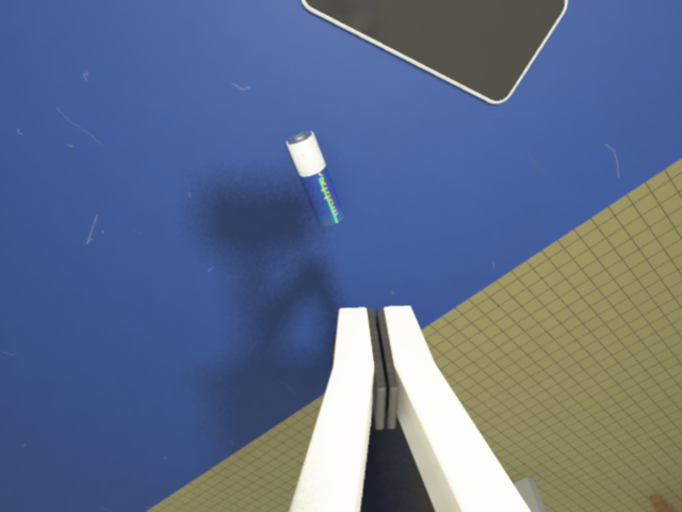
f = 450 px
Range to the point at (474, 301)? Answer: 1.279m
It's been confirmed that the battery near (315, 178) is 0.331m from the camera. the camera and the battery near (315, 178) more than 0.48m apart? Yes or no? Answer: no
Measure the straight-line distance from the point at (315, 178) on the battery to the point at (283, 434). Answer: 1.475m
